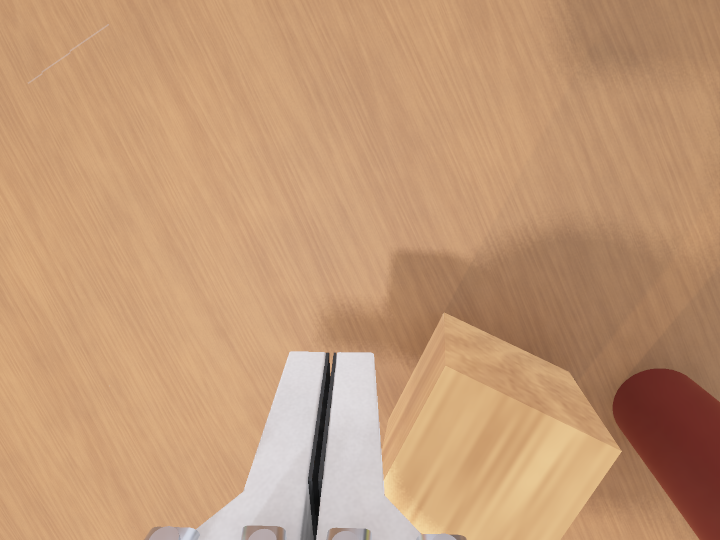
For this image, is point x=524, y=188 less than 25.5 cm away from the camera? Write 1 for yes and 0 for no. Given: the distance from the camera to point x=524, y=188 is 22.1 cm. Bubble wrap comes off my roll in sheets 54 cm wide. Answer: 1
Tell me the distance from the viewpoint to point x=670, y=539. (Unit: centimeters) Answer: The depth is 24.3 cm.
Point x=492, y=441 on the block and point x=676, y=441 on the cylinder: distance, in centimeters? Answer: 7.4 cm
